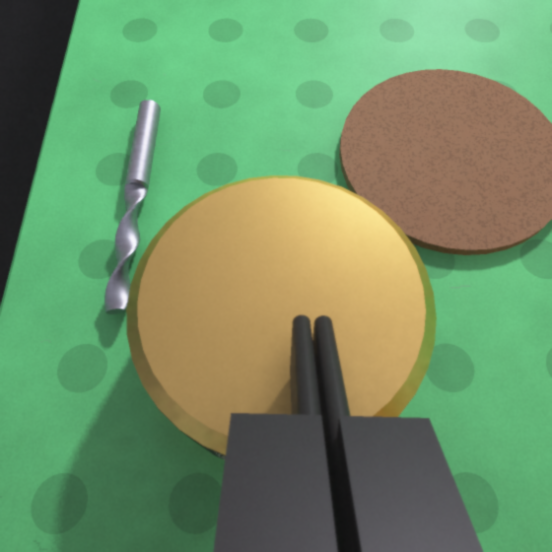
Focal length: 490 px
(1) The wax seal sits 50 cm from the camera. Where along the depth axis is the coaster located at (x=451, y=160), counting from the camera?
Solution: About 19 cm from the camera.
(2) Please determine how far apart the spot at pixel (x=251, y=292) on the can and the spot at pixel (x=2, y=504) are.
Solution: About 10 cm, straight-line.
